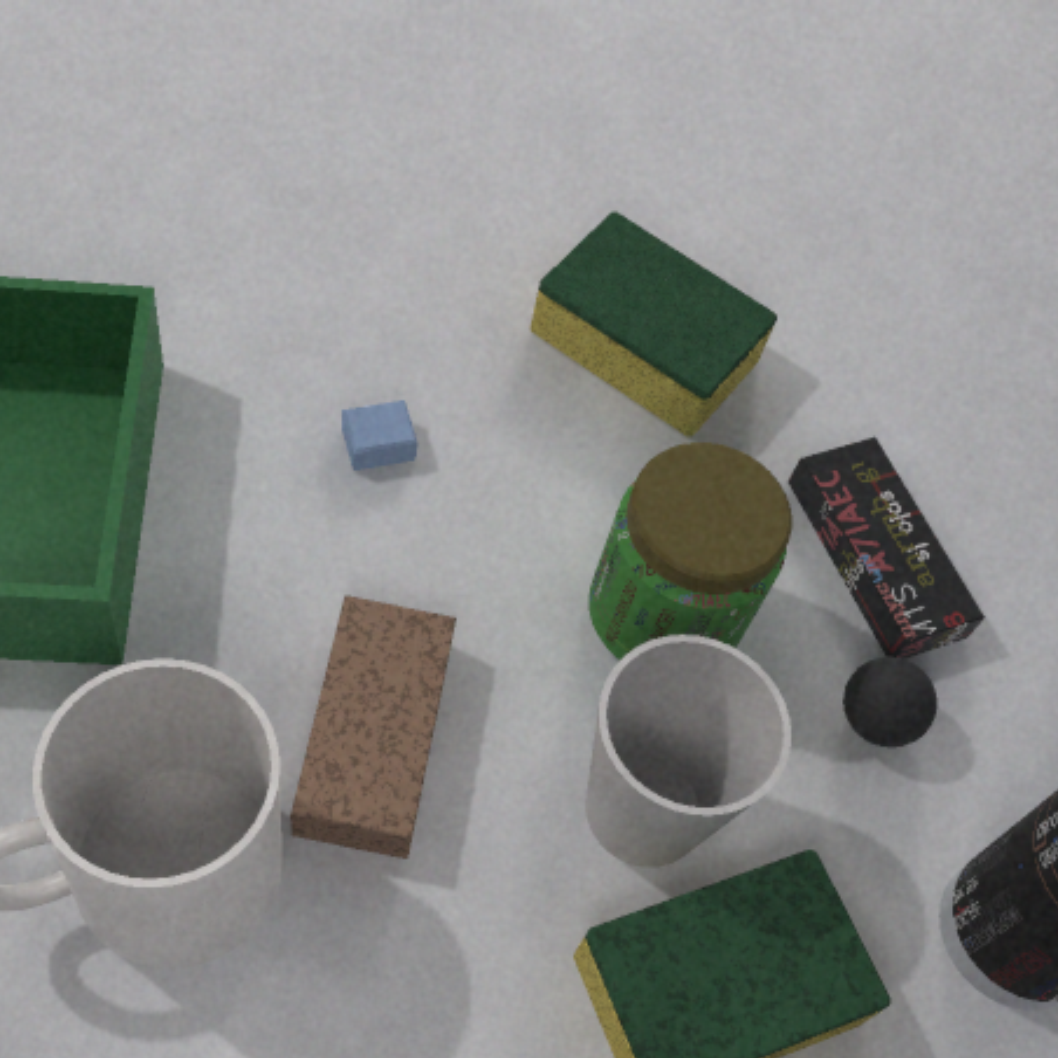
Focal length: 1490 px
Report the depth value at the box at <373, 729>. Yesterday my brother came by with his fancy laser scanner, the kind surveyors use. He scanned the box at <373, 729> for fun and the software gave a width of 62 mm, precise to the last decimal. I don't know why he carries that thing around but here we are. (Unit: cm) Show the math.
Real size = 6.2 cm (as stated)
Edge pixels: (316, 715), (430, 738)
Apparent size = √((430 − 316)² + (738 − 715)²) = 116 px
Distance from the camera = focal length × real size ÷ apparent size = 1490 × 6.2 ÷ 116 = 79.6 cm
